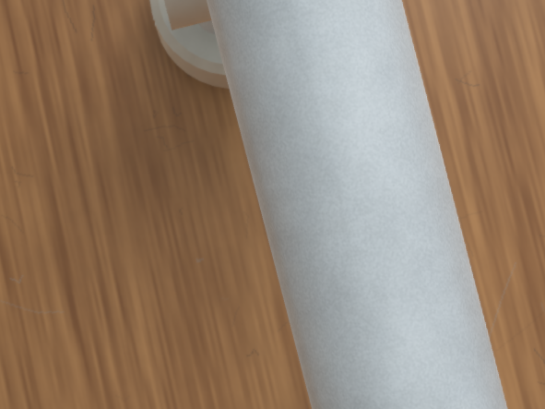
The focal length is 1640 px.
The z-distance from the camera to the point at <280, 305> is 77 centimeters.
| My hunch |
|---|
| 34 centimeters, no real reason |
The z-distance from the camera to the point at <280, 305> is 77 centimeters.
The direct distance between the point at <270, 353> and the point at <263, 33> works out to 40 centimeters.
